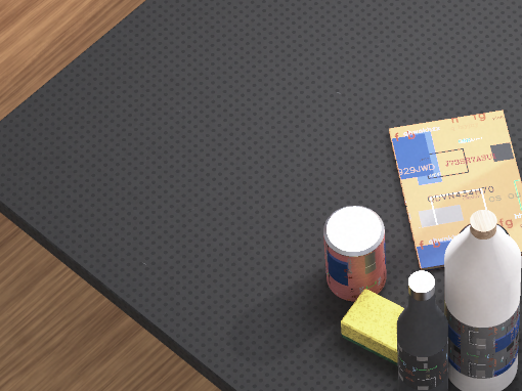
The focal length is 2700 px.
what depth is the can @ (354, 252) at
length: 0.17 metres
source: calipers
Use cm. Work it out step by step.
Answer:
Actual size ≈ 17.0 cm (as stated)
Endpoints: (352, 206), (357, 299)
Size in the image = sqrt((357 - 352)^2 + (299 - 206)^2) = 93 px
Depth = focal length * actual size / size in the image = 2700 * 17.0 / 93 = 493.5 cm
